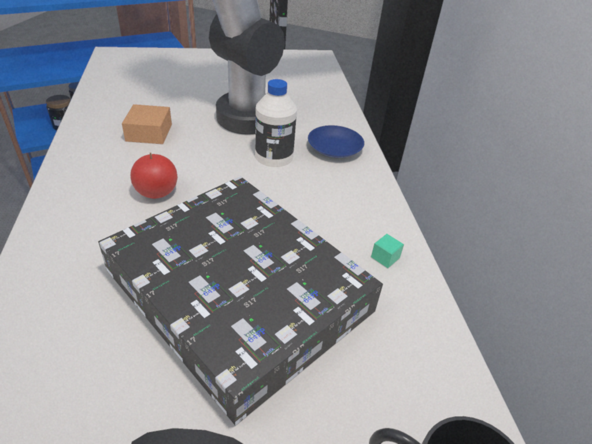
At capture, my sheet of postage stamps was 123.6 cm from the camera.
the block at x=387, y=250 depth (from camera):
60.4 cm.
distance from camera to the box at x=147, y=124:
77.8 cm.
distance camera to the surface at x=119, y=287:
56.4 cm.
